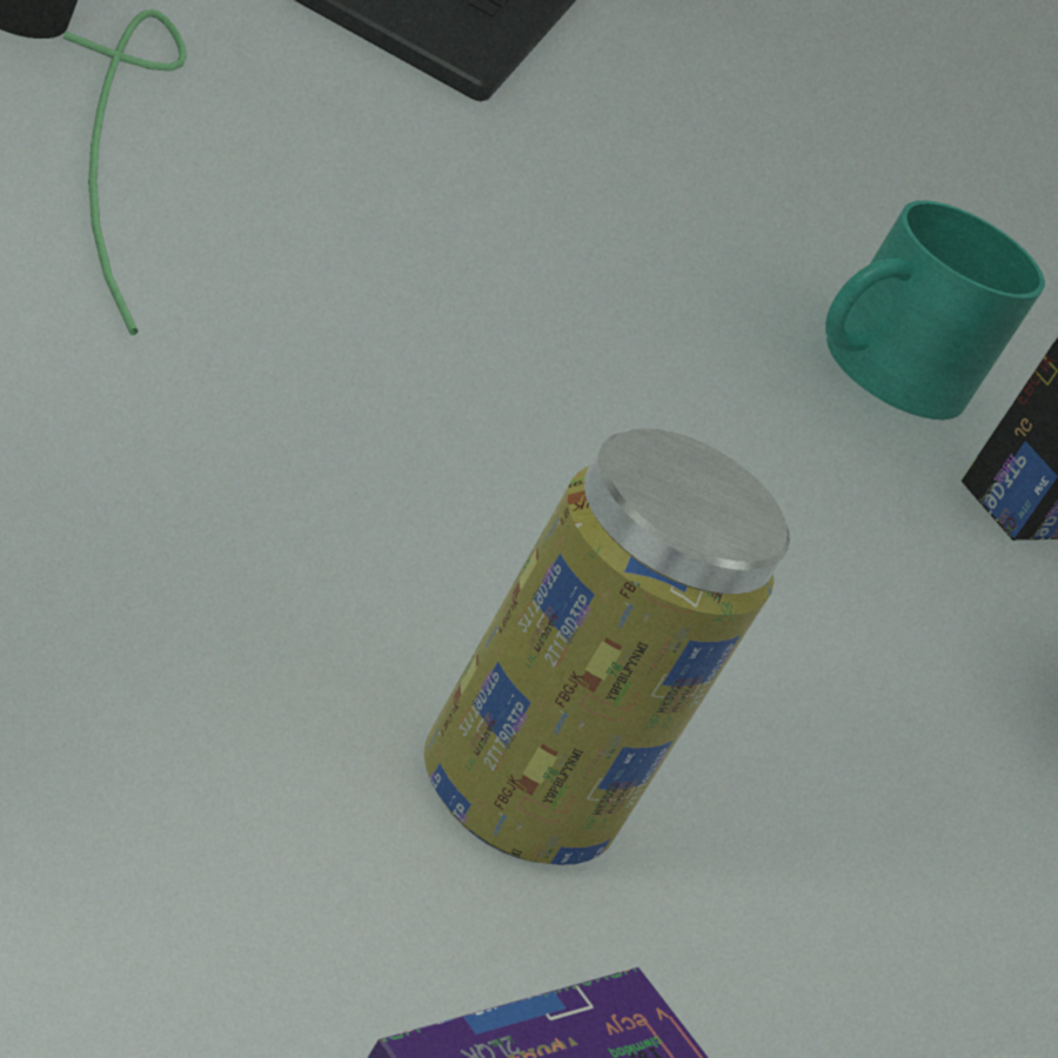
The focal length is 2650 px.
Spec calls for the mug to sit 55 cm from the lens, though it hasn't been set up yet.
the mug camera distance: 134.9 cm
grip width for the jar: 7.9 cm
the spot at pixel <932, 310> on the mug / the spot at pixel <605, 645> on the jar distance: 50.3 cm
